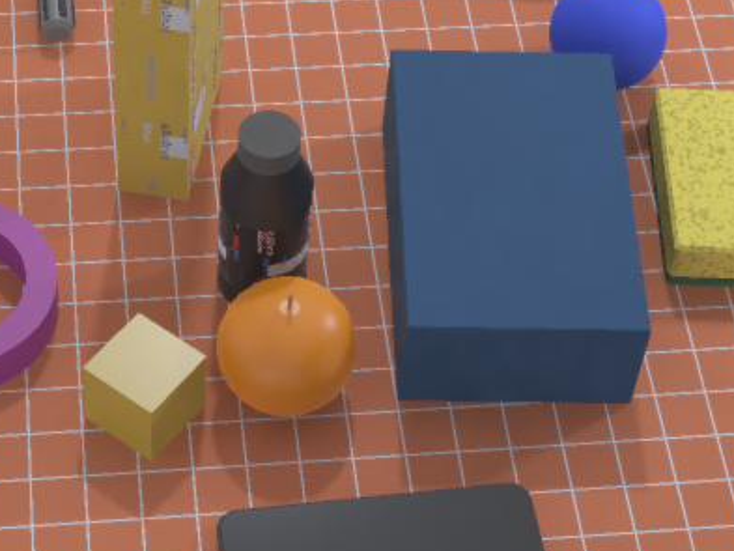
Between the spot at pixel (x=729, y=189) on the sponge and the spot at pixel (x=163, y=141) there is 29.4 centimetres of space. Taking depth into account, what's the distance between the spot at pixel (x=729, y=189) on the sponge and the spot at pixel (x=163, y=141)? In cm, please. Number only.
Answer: 29.4
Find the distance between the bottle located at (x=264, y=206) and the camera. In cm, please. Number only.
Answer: 104.1
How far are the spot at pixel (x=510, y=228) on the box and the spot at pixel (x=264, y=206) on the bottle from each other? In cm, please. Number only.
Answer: 12.4
